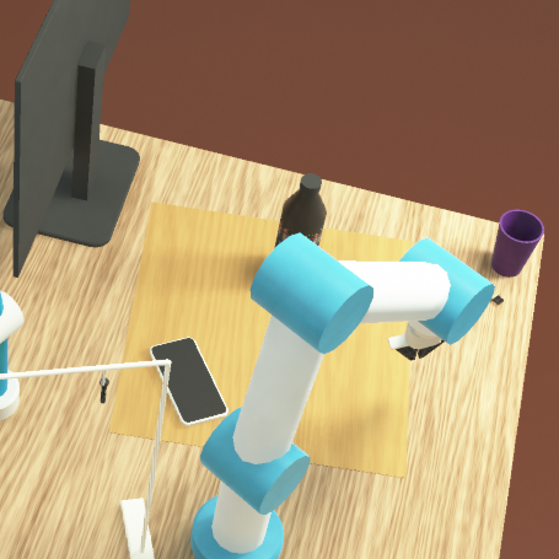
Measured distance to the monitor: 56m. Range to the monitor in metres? That 56m doesn't fit this picture. I'd estimate 2.14m.
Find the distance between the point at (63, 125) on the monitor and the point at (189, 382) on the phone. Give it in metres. 0.4m
